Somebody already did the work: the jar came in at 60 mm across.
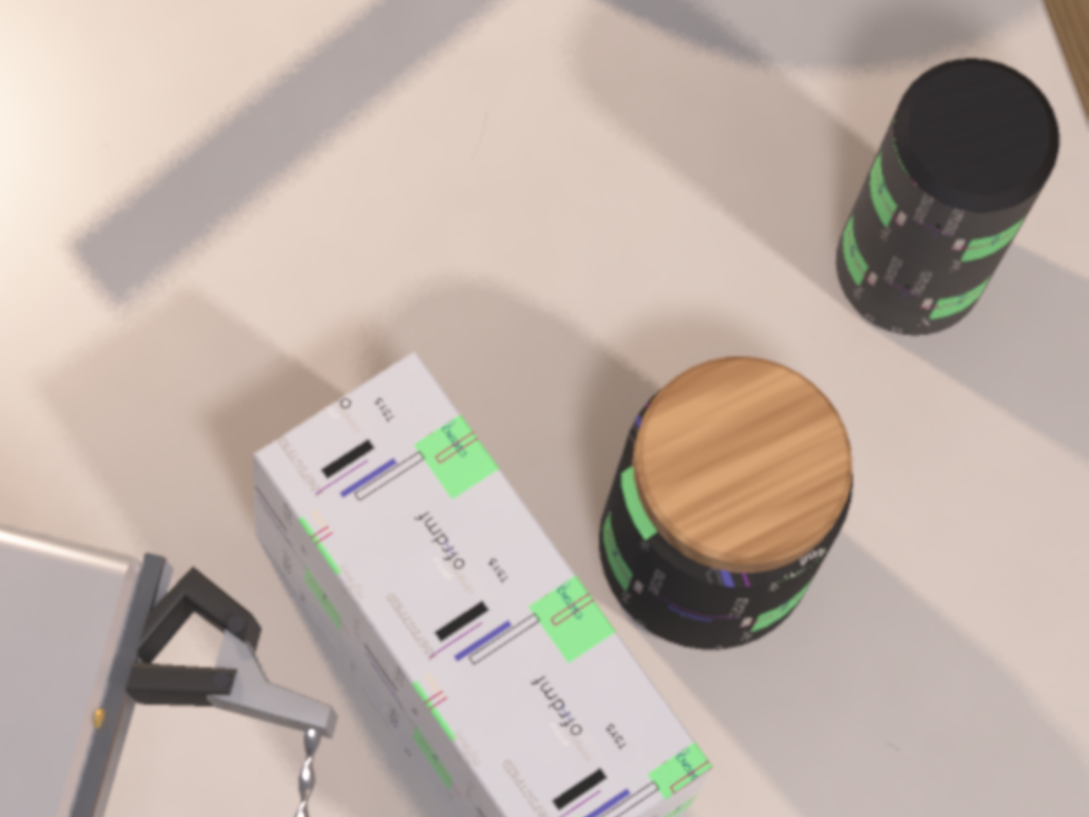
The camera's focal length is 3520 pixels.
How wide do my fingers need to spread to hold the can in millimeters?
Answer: 43 mm
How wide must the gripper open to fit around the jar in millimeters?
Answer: 60 mm
